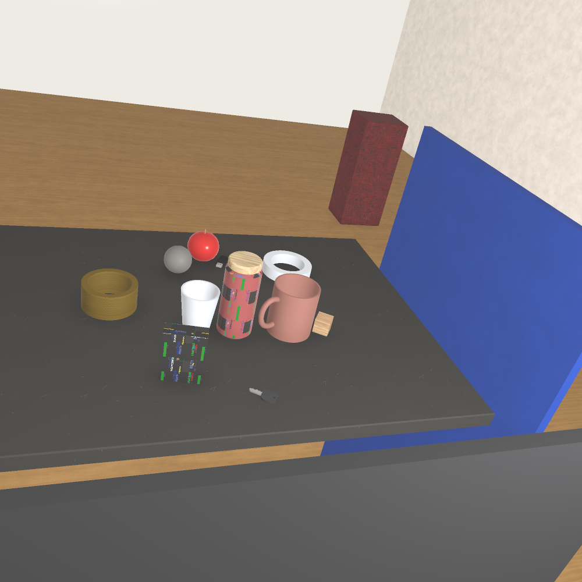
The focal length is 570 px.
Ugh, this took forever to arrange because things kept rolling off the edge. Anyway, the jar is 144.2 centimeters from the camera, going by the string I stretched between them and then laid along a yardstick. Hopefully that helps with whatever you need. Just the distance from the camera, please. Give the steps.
Distance from the camera = 144.2 cm (as stated)
There's nothing to calculate: the depth is 144.2 cm.
